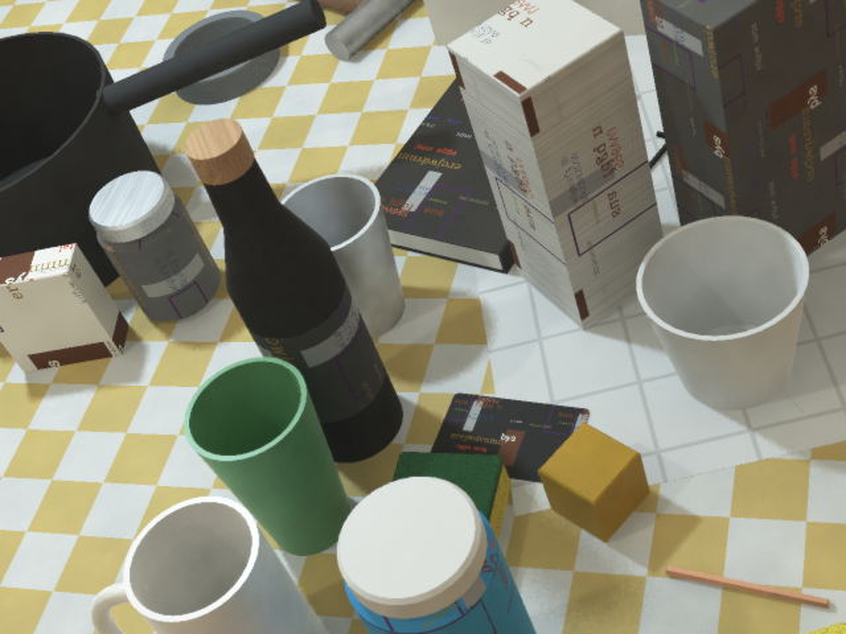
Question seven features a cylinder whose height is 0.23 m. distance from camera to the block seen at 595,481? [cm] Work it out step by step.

Real span ≈ 5.2 cm
Edge pixels: (559, 449), (631, 513)
Apparent span = √((631 − 559)² + (513 − 449)²) = 96 px
Focal length ≈ 1310 px
Distance = focal length × real span / apparent span = 1310 × 5.2 / 96 = 71.0 cm
